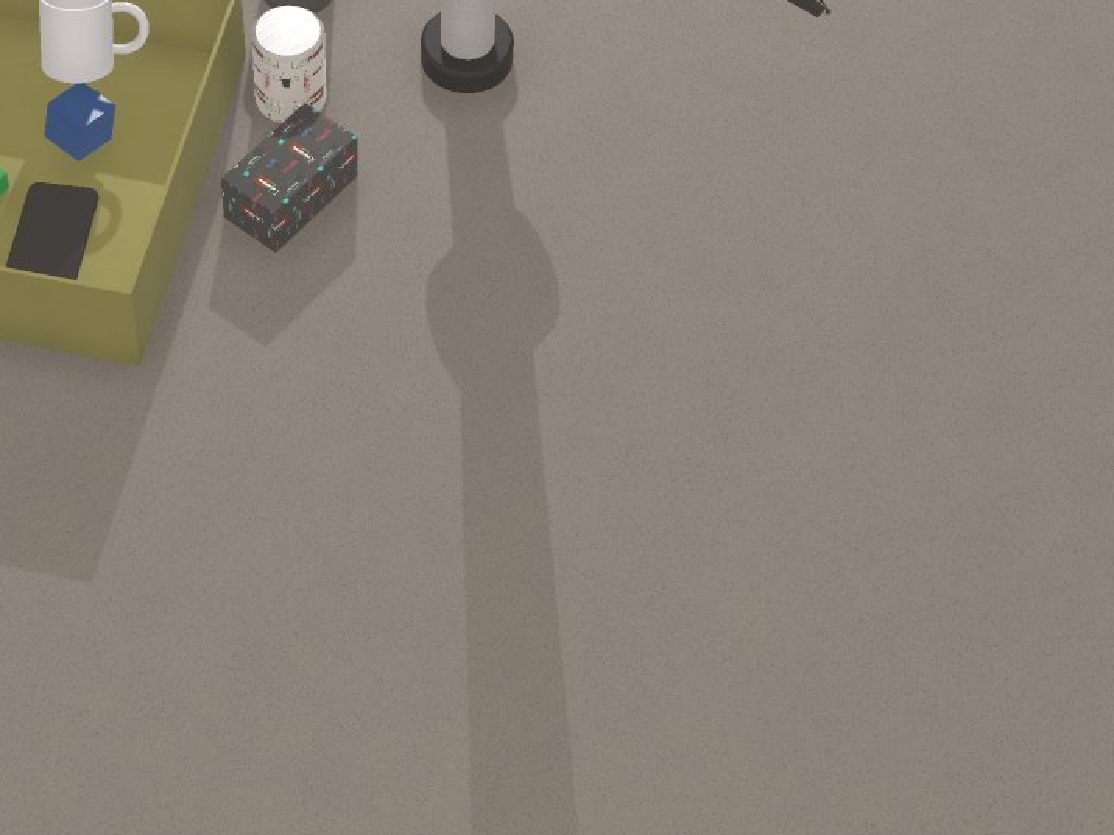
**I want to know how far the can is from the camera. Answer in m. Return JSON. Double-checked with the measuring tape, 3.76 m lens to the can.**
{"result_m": 3.76}

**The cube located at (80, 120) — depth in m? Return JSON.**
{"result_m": 3.72}

